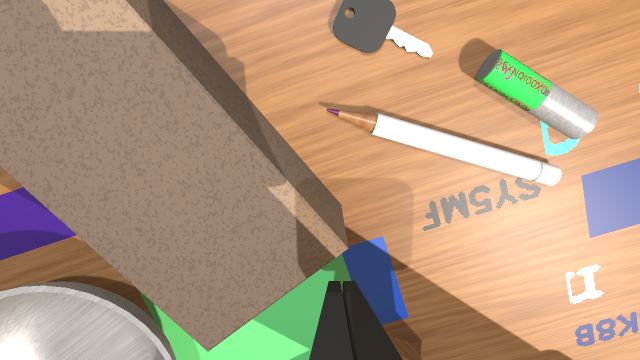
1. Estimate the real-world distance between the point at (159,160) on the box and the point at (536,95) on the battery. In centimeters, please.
14.4 cm
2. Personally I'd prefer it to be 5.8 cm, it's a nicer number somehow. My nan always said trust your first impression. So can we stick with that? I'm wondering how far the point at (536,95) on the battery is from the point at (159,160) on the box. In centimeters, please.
14.4 cm
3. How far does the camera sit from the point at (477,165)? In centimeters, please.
17.7 cm
